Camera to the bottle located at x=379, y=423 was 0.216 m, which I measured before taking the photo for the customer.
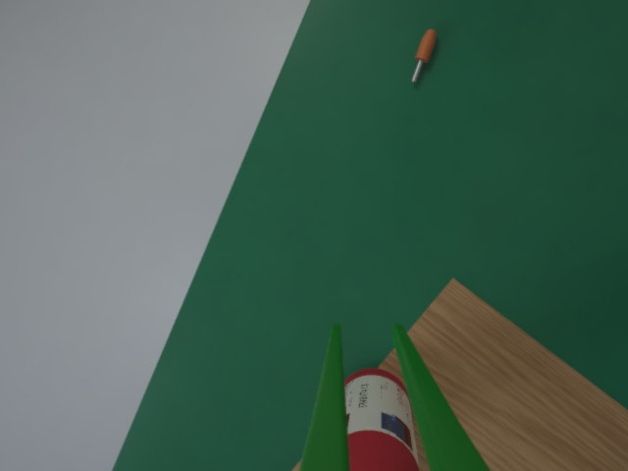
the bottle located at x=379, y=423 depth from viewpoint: 0.216 m.
